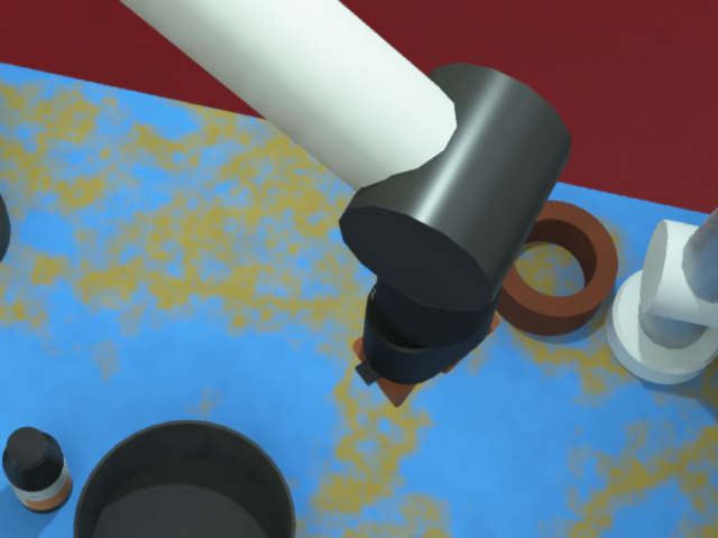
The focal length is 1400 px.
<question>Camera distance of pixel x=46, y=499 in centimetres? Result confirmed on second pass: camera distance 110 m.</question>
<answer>I think there's been a mix-up: it looks like 112.1 cm, not 110 m.</answer>
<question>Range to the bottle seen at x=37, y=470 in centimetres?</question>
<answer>107.1 cm</answer>
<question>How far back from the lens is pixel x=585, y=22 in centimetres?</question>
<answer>252.1 cm</answer>
